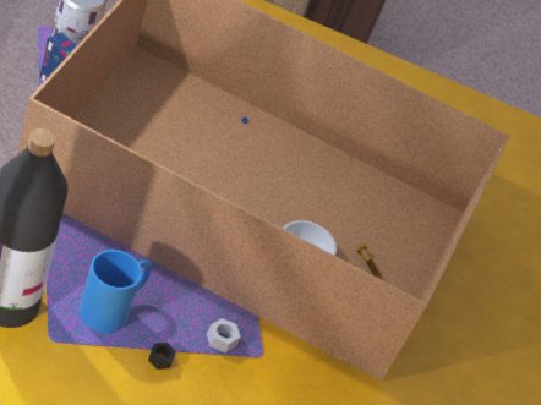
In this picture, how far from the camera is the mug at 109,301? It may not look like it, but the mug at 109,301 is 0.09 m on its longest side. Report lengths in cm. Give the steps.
Actual size ≈ 9.0 cm (as stated)
Edge pixels: (90, 328), (128, 253)
Size in the image = √((128 - 90)² + (328 - 253)²) = 84 px
Focal length ≈ 1360 px
Depth = focal length × actual size / size in the image = 1360 × 9.0 / 84 = 145.7 cm
